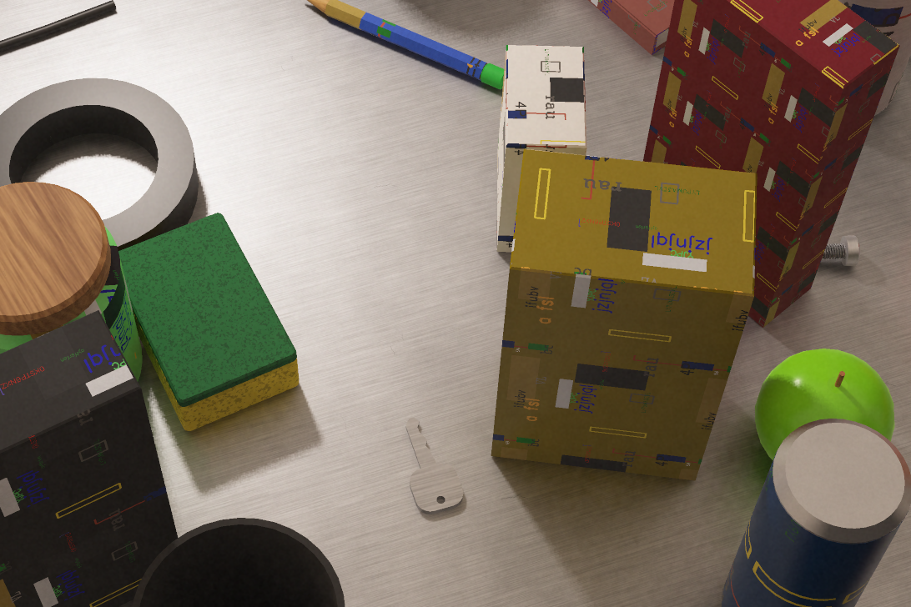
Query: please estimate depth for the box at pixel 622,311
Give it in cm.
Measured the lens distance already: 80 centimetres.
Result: 80
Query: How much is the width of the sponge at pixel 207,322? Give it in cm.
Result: 7.2
